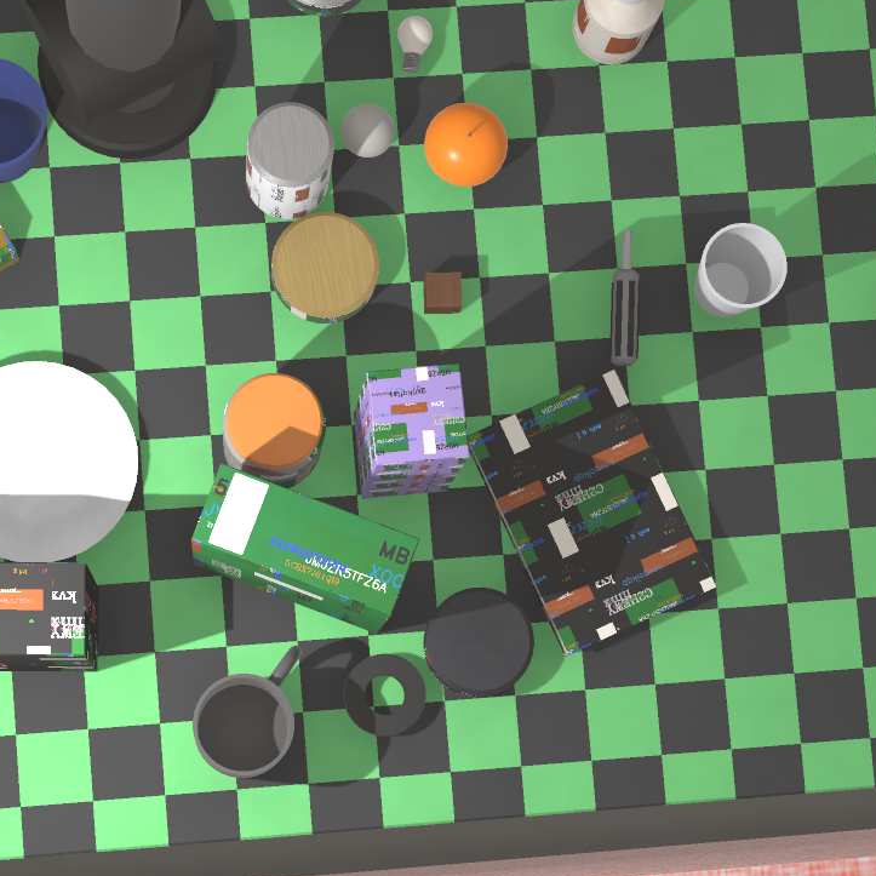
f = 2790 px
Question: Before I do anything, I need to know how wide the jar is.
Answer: It measures about 8 centimeters.

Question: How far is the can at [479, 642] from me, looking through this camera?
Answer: It's about 217 centimeters away.

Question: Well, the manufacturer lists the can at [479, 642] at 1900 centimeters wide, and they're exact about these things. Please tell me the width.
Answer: I think there's been a mix-up: it looks like 9 centimeters, not 1900 centimeters.

